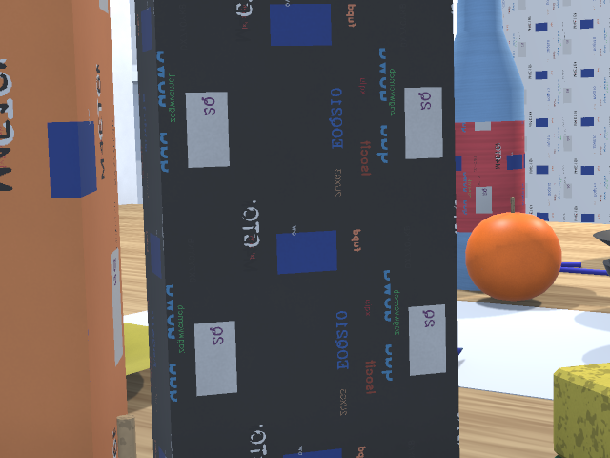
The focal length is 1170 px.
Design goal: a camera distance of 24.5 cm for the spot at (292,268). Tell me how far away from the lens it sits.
Its depth is about 33.5 cm.
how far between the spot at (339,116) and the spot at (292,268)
Around 4.6 cm.
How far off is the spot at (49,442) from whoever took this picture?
Depth: 35.8 cm.
